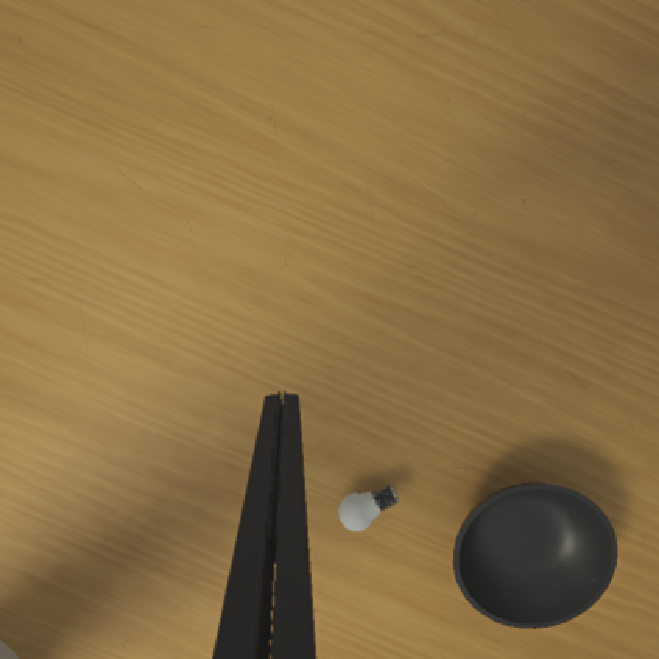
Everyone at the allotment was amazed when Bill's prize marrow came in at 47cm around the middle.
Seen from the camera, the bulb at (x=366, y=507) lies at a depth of 23cm.
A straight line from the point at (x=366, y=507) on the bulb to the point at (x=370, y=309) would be 11cm long.
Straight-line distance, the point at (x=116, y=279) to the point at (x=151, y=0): 14cm.
